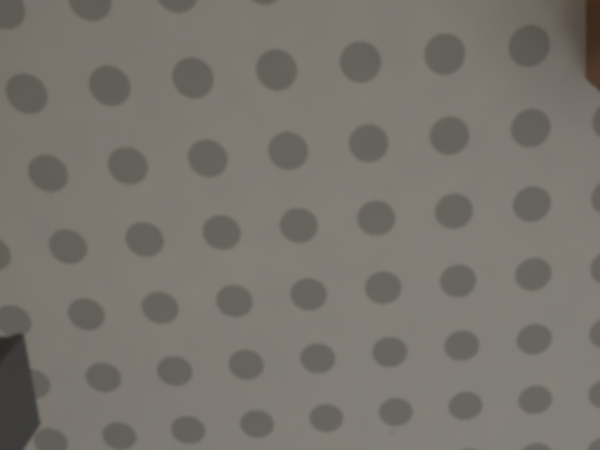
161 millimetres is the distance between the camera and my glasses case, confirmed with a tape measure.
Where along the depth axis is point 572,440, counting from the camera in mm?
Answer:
186
